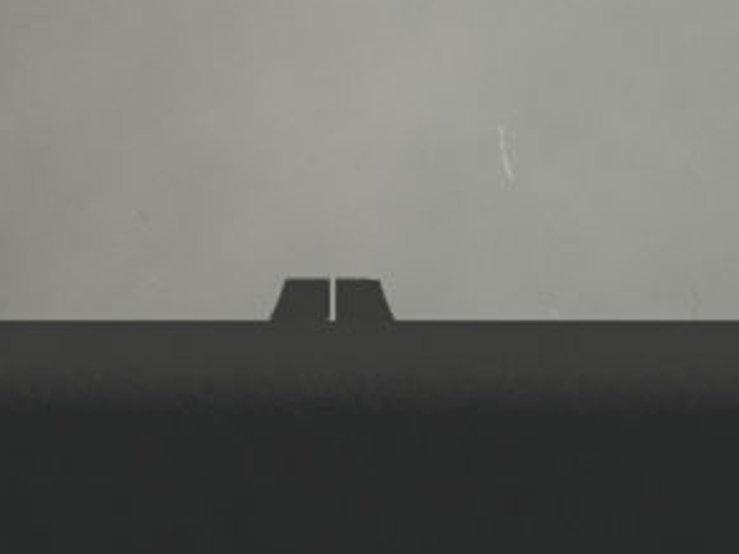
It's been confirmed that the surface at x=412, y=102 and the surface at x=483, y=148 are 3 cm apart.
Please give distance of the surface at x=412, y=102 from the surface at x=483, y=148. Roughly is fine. 3 cm
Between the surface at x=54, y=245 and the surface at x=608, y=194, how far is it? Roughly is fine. 20 cm
